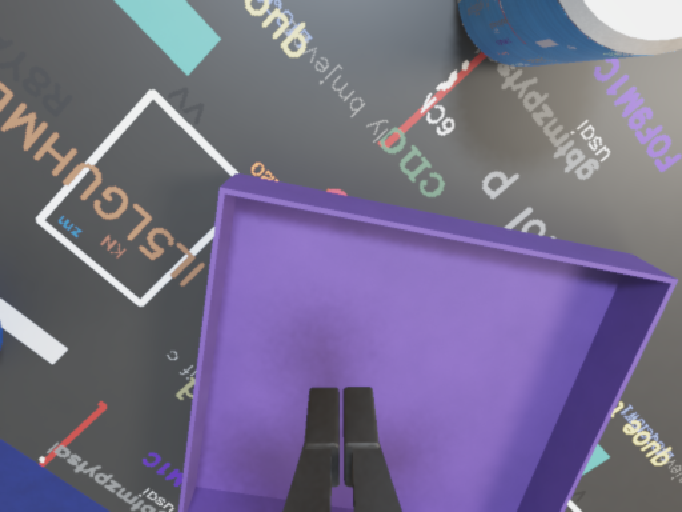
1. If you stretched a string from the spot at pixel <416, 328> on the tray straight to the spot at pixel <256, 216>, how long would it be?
0.122 m
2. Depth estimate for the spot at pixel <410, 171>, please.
0.267 m
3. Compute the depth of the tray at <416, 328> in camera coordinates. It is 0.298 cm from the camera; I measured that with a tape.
0.298 cm can't be right. It looks like about 0.298 m.
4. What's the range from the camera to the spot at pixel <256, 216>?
0.271 m
